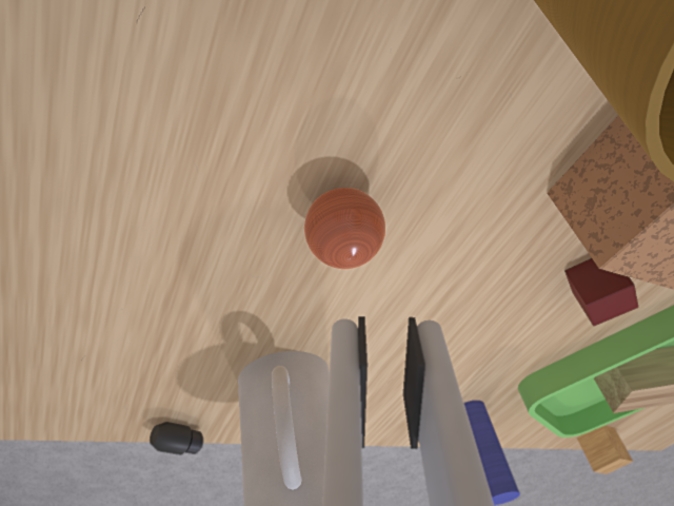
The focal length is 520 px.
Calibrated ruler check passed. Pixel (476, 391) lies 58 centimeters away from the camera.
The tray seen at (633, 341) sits 52.3 centimeters from the camera.
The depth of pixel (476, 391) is 58 centimeters.
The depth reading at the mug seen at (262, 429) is 41.4 centimeters.
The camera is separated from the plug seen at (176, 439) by 49.6 centimeters.
